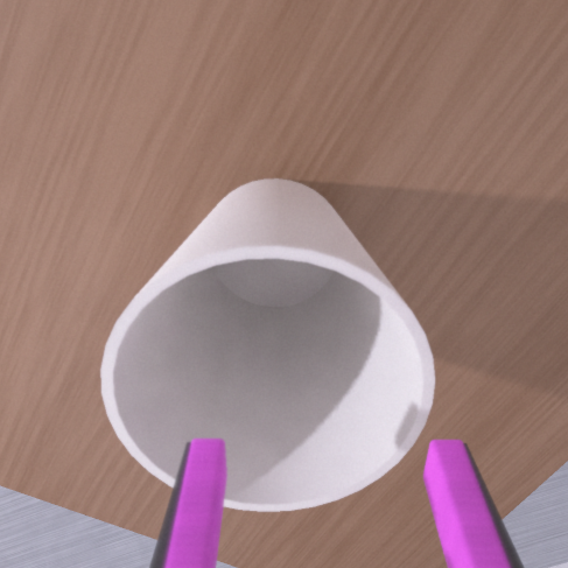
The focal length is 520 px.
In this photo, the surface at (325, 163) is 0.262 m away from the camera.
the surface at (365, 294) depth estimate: 0.231 m
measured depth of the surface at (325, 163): 0.262 m
